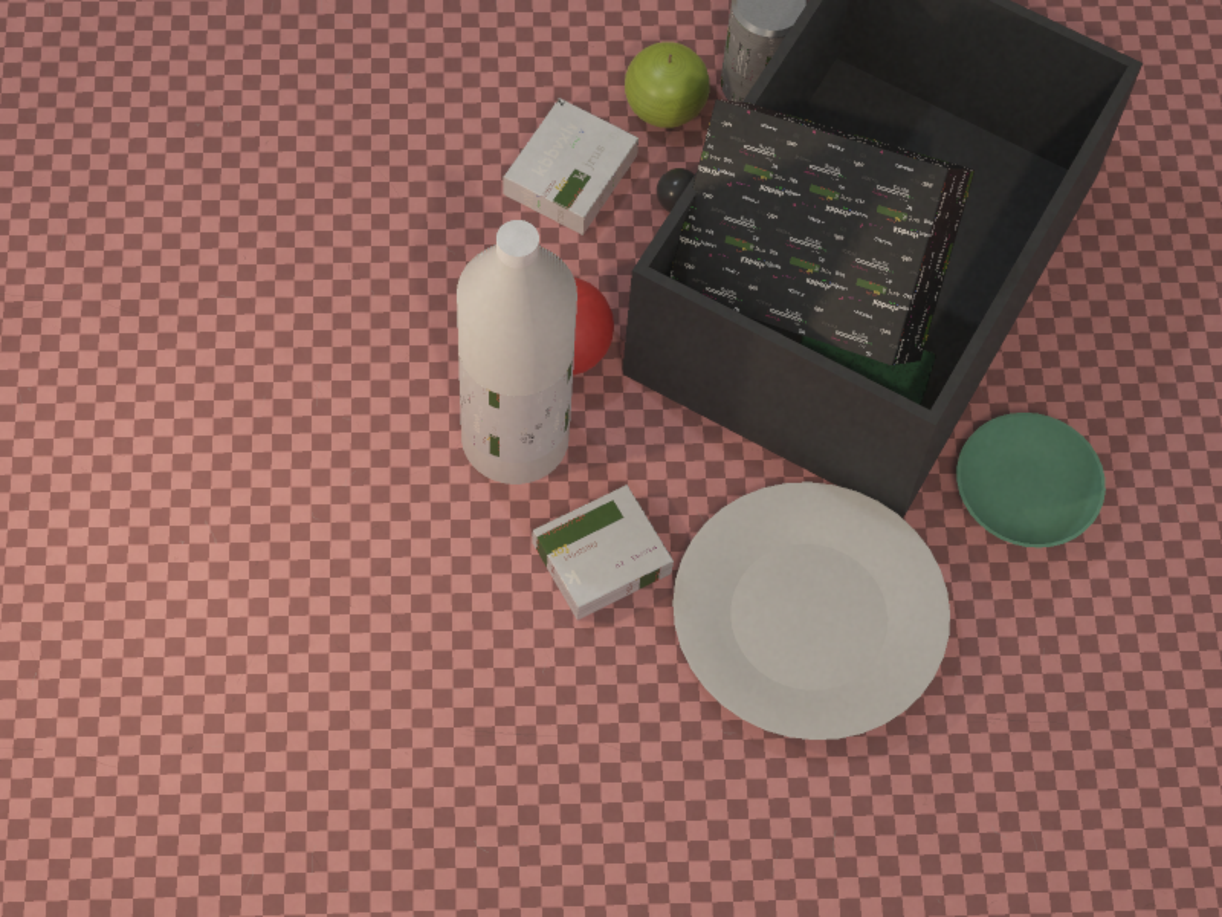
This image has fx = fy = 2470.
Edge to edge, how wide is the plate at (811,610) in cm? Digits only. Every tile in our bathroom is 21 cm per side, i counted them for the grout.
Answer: 22
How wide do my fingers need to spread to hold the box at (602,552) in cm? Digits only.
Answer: 9
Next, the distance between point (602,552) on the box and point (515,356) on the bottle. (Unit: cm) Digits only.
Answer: 21
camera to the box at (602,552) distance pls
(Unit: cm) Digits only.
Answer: 194
